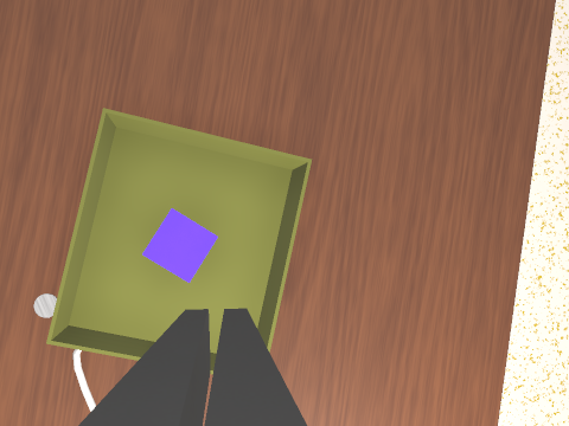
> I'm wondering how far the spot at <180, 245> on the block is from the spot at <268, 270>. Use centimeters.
9 centimeters
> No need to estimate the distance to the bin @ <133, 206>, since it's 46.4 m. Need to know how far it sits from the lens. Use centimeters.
46.4 m can't be right. It looks like about 46.4 centimeters.
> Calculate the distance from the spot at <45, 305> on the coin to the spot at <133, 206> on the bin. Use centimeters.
10.9 centimeters
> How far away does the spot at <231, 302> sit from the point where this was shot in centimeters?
47.7 centimeters
